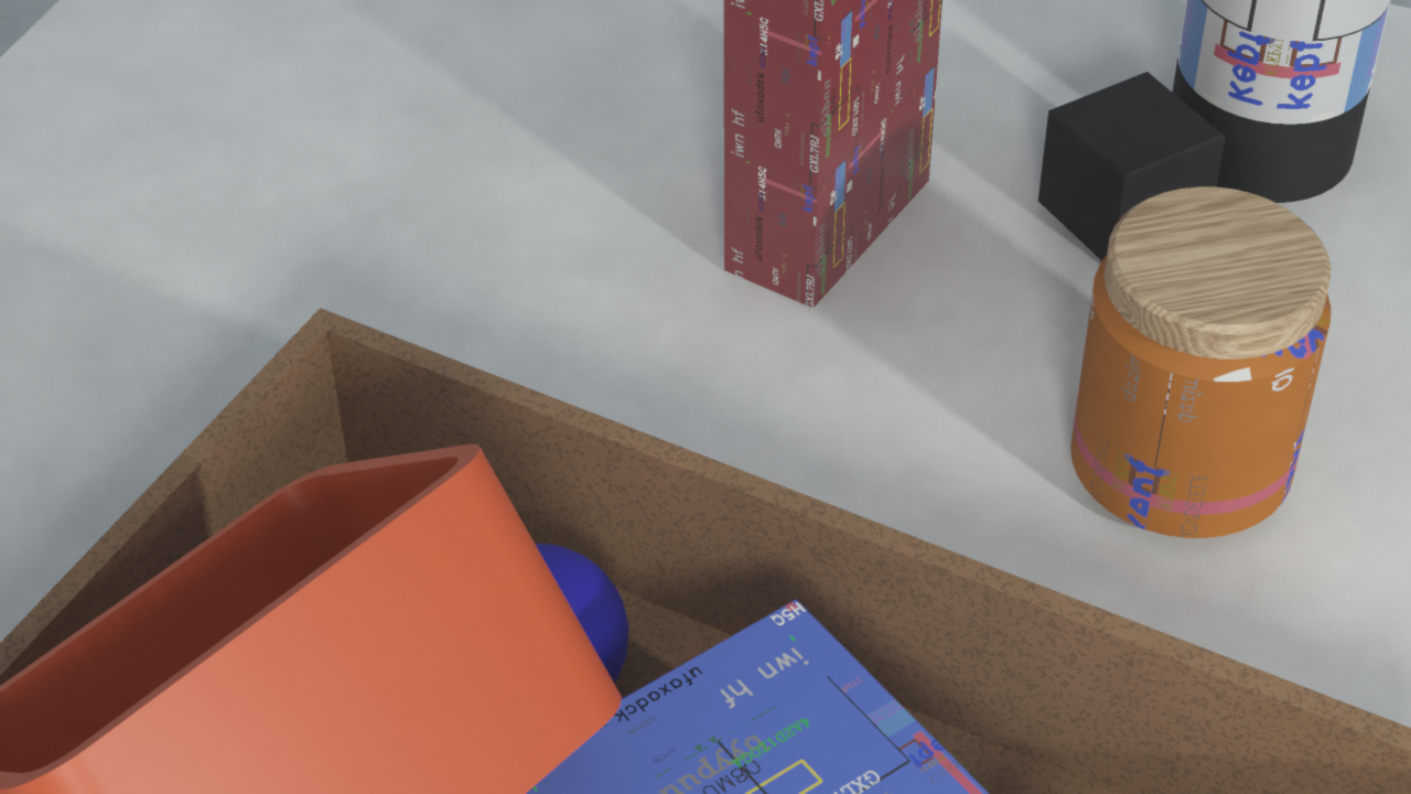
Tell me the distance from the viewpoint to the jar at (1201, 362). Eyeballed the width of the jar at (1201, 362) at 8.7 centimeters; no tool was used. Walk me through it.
True span ≈ 7.6 cm
Edges: (1084, 345), (1317, 379)
Apparent span = sqrt((1317 - 1084)^2 + (379 - 345)^2) = 235 px
Focal length ≈ 2440 px
Depth = focal length * true span / apparent span = 2440 * 7.6 / 235 = 78.9 cm
